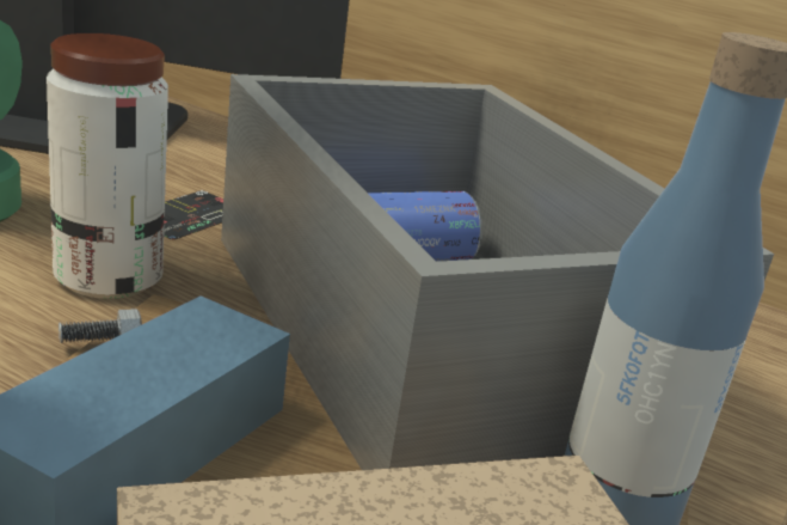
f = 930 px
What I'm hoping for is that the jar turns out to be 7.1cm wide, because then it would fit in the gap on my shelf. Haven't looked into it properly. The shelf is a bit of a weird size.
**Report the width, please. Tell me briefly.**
Edge to edge, the jar spans 6.4cm.

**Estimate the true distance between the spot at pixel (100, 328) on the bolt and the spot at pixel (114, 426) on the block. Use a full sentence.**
The distance from the spot at pixel (100, 328) on the bolt to the spot at pixel (114, 426) on the block is 14.5cm.

